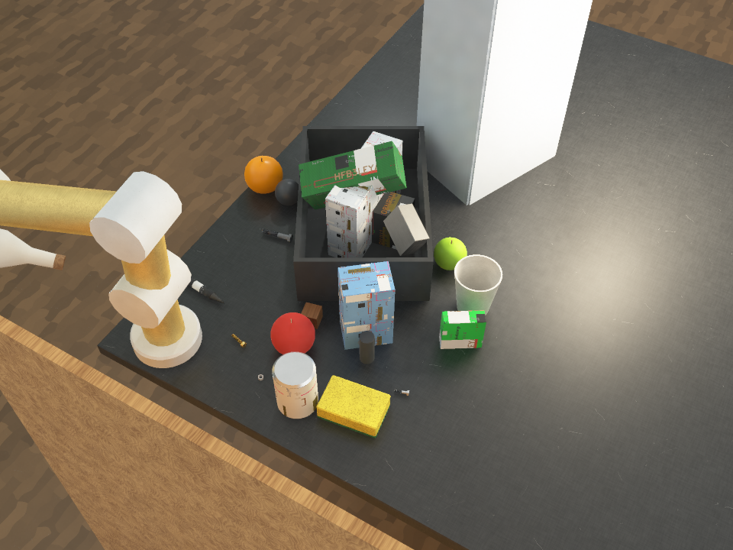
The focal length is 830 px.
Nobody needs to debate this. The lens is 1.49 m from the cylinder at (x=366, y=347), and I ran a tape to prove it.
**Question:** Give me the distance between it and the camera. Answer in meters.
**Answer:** 1.49 m.

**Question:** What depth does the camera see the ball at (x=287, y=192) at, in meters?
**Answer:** 1.75 m.

